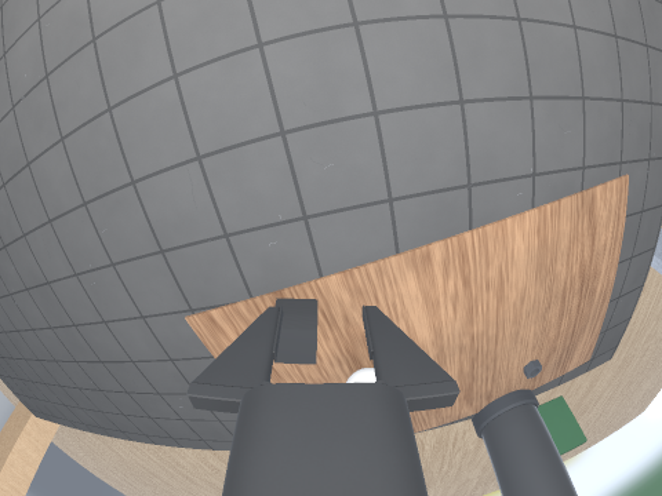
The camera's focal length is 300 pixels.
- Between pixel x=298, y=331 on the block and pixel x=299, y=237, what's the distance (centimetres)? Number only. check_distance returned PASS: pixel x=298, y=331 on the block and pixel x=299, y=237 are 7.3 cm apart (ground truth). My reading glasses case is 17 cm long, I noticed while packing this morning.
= 7.3
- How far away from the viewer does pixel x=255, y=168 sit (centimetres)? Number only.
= 21.1
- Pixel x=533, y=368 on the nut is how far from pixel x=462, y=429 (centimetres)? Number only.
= 235.9
